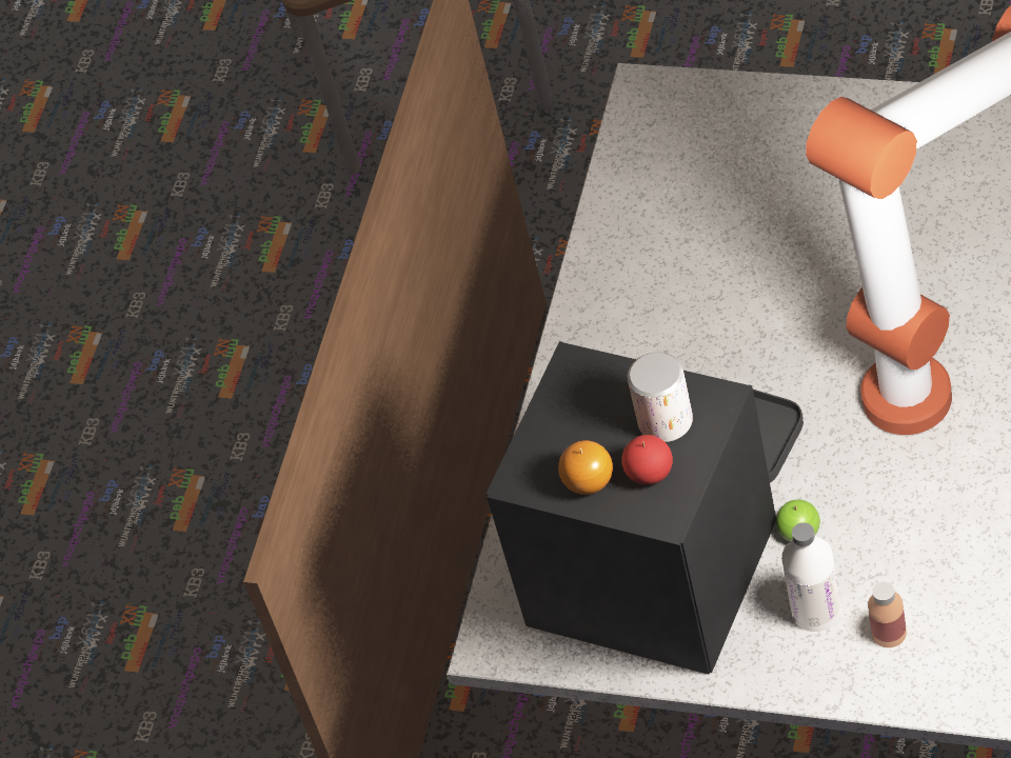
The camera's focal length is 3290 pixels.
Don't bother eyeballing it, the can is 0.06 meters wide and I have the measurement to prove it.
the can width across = 0.06 meters
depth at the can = 3.52 meters
